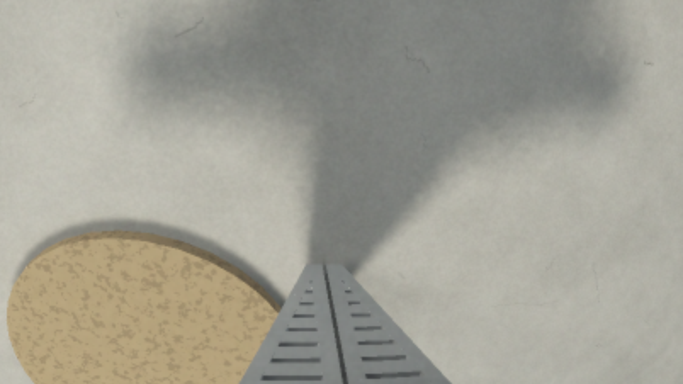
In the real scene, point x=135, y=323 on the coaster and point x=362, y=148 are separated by 7.9cm, point to point.
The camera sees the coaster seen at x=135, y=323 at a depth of 11.7cm.
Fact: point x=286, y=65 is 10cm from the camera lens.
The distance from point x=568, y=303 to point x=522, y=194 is 5.1cm.
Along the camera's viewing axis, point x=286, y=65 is 10cm out.
